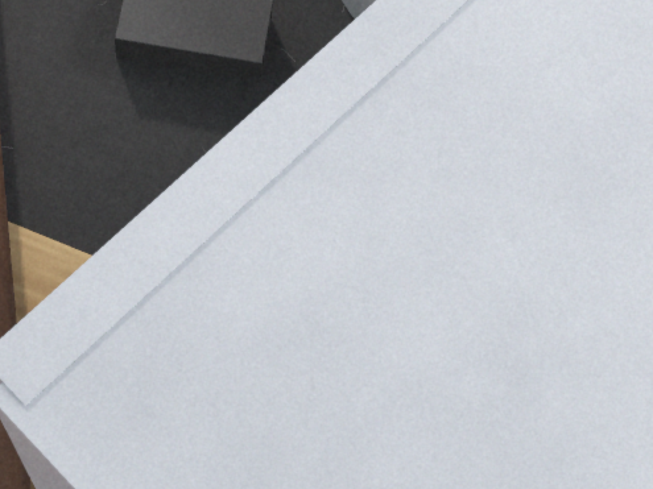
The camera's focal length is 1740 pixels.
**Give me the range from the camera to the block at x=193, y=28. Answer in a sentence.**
The block at x=193, y=28 is at a depth of 657 mm.

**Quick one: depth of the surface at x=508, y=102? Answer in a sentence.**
The camera depth at the surface at x=508, y=102 is 332 mm.

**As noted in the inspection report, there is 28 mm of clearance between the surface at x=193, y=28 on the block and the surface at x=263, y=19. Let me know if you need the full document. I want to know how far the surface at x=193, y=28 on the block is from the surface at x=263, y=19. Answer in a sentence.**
The straight-line distance between the surface at x=193, y=28 on the block and the surface at x=263, y=19 is 28 mm.

